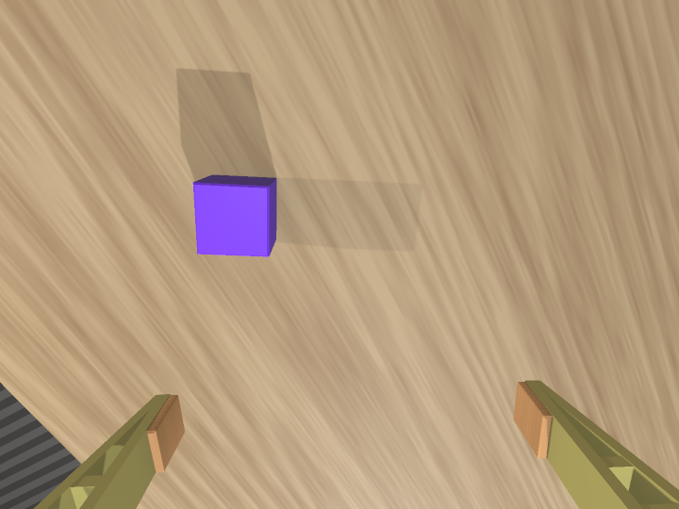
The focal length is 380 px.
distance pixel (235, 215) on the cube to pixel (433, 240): 0.132 metres
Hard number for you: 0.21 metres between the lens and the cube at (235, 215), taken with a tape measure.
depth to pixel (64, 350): 0.275 metres
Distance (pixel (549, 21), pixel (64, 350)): 0.385 metres
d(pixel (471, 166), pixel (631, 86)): 0.107 metres
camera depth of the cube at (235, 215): 0.21 metres
